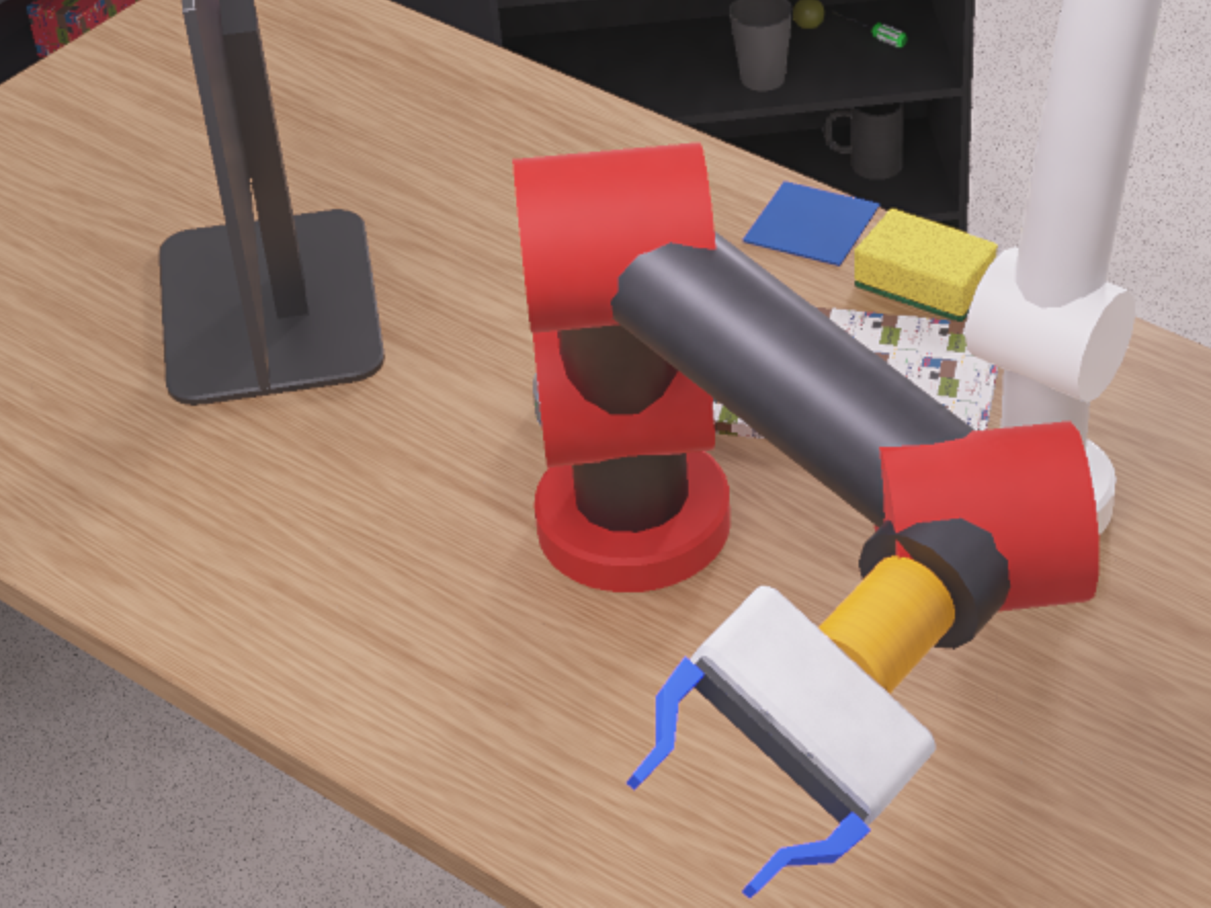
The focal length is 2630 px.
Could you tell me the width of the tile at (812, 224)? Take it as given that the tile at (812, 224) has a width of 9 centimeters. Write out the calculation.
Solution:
Physical size ≈ 9.0 cm, as given
There's nothing to calculate: the width is 9.0 cm.
